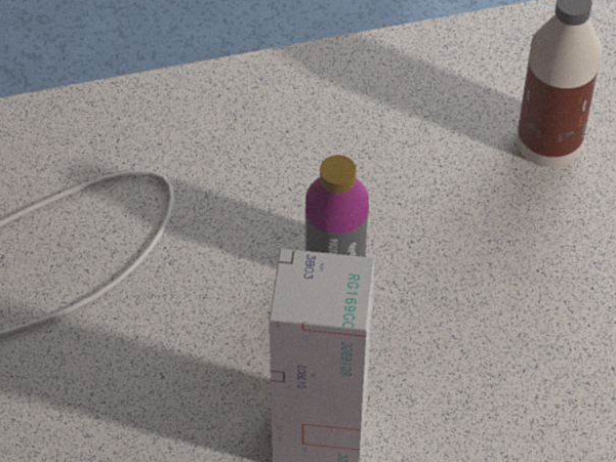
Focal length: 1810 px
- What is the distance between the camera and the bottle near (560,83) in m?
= 1.55
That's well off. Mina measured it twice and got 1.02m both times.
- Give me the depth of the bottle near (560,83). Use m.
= 1.02
